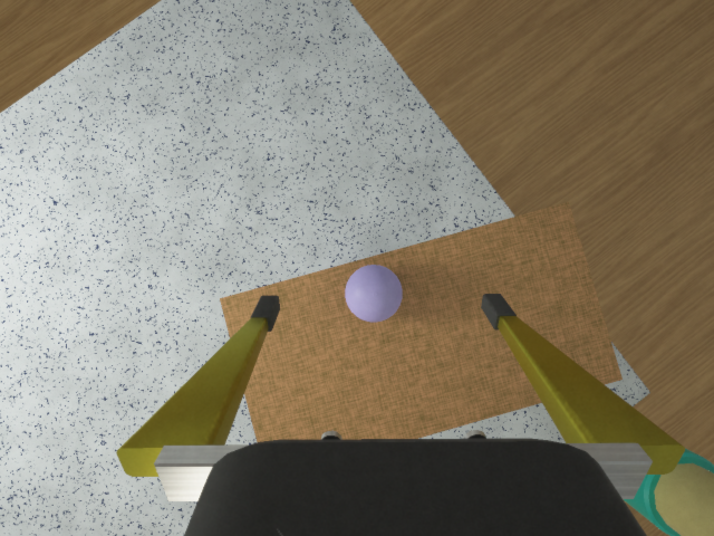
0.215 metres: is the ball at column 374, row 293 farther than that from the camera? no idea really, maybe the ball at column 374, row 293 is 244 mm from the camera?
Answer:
yes
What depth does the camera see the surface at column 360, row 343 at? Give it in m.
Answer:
0.396 metres or so.
